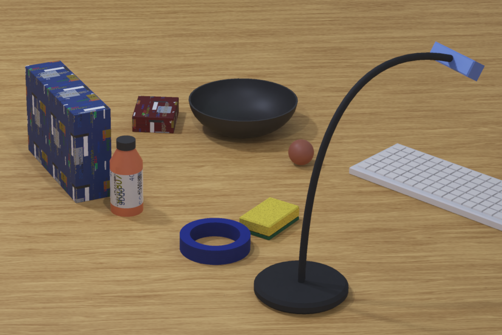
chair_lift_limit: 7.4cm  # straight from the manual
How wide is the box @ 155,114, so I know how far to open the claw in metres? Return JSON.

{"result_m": 0.08}

